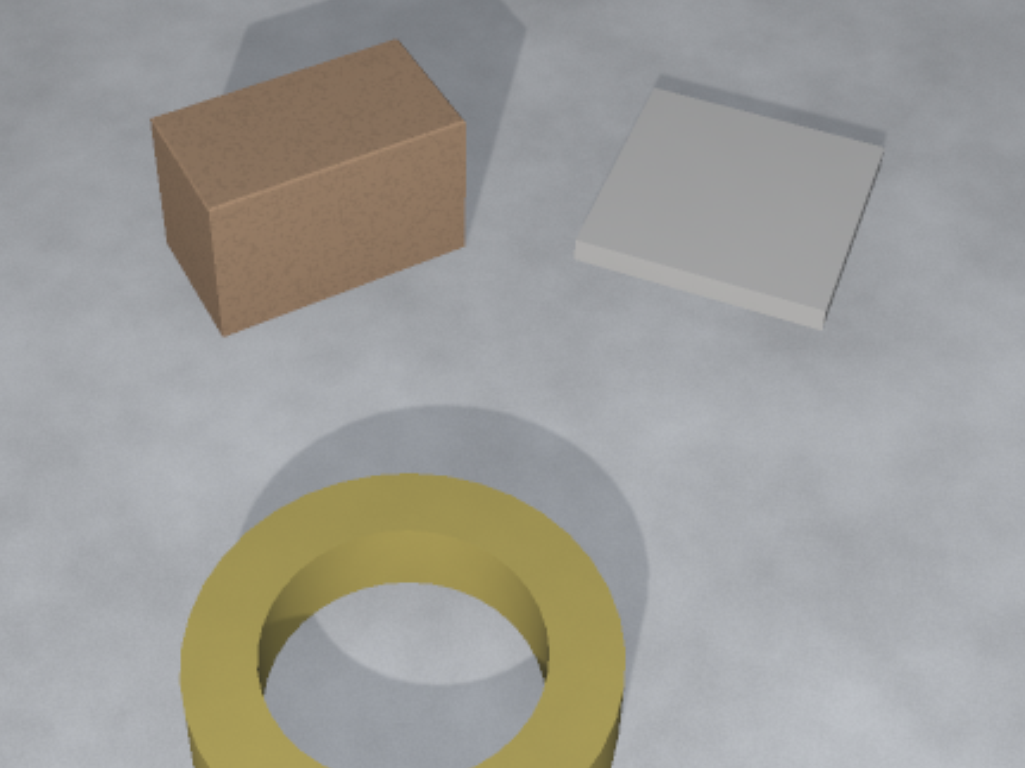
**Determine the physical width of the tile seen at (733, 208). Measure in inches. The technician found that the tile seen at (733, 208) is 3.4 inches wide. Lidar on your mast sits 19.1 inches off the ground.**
3.4 inches

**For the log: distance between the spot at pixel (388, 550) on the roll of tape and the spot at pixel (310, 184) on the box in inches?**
4.6 inches

